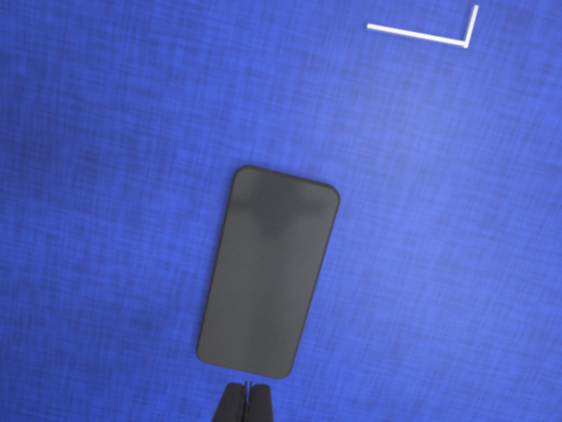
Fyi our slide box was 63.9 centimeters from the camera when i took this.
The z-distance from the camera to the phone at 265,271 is 23.3 centimeters.
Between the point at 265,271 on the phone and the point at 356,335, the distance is 8.1 centimeters.
